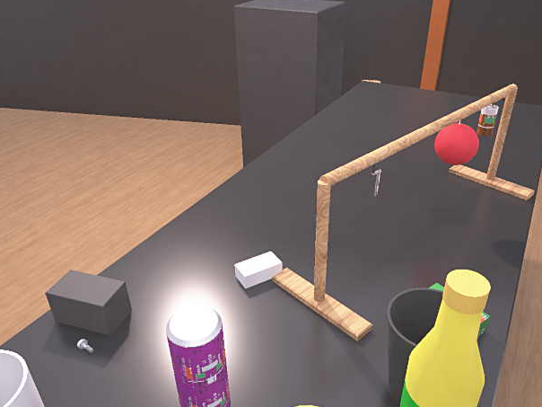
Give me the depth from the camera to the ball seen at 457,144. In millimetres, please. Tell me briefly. The depth is 726mm.
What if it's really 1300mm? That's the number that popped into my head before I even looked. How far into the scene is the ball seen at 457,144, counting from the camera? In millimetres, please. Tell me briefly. The ball seen at 457,144 sits about 726mm away.
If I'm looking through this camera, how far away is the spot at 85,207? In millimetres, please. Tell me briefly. Depth: 2171mm.
